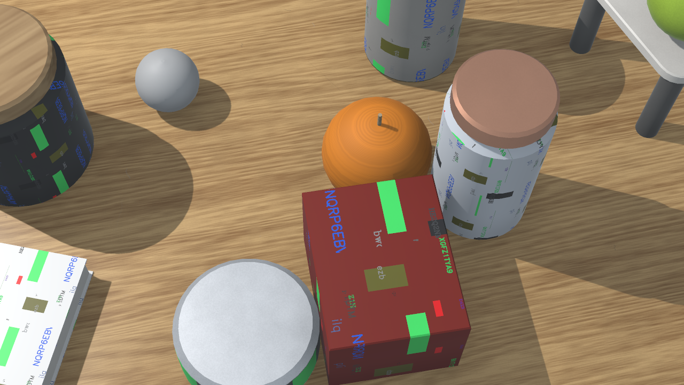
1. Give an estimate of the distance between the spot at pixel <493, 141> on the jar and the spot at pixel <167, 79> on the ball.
~23 cm
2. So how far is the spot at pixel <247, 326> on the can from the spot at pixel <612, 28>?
That's roughly 35.4 cm.
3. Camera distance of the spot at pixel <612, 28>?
Roughly 70.8 cm.
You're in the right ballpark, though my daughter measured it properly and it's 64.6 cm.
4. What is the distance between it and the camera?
64.6 cm from the camera.
